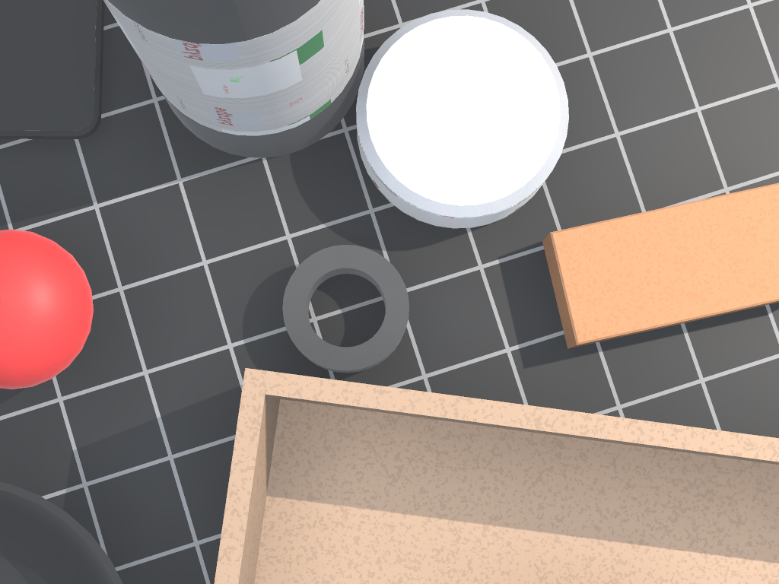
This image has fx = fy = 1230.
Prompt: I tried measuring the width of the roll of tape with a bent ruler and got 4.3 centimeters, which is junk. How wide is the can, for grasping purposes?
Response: Roughly 8.4 centimeters

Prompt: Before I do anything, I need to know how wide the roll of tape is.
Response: Roughly 5.1 centimeters

